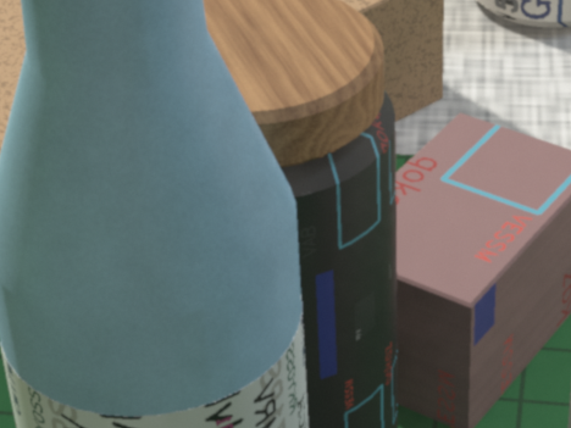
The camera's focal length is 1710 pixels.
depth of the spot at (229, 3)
0.391 meters, roughly.
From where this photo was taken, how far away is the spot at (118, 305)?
Depth: 0.301 meters.
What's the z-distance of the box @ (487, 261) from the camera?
Depth: 0.456 meters.
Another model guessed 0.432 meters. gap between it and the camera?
About 0.456 meters from the camera.
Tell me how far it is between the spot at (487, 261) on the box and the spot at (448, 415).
Somewhere around 0.046 meters.
